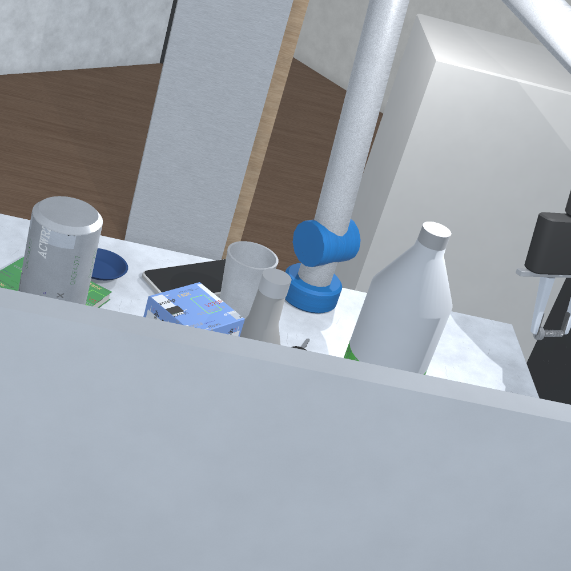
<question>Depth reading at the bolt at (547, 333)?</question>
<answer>125.1 centimetres</answer>
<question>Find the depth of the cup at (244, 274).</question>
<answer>139.3 centimetres</answer>
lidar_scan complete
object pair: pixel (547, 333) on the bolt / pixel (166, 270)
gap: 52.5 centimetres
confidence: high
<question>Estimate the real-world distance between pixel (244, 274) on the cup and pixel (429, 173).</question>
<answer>97.3 centimetres</answer>
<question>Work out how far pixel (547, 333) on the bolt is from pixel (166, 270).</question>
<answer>52.5 centimetres</answer>
